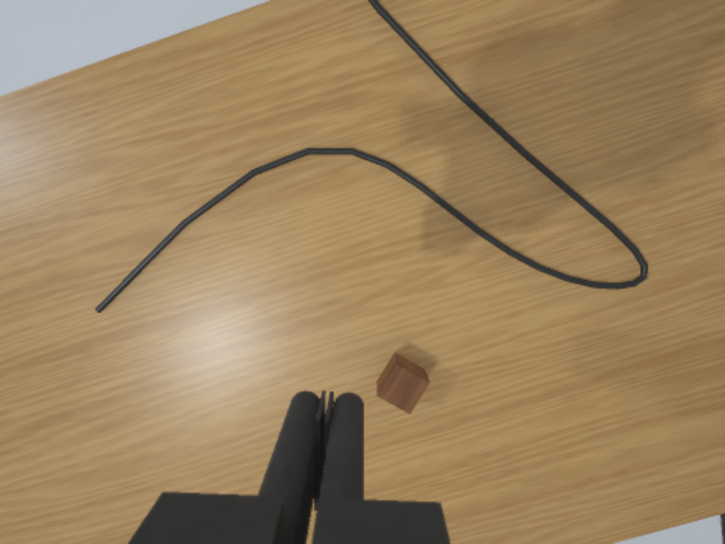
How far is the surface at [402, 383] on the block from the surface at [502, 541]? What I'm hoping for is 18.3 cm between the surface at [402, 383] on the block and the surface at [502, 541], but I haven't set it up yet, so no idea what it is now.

~11.5 cm

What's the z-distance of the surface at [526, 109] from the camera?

23.3 cm from the camera.

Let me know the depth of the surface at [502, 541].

About 26.8 cm.

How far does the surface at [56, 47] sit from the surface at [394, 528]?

Somewhere around 26.3 cm.

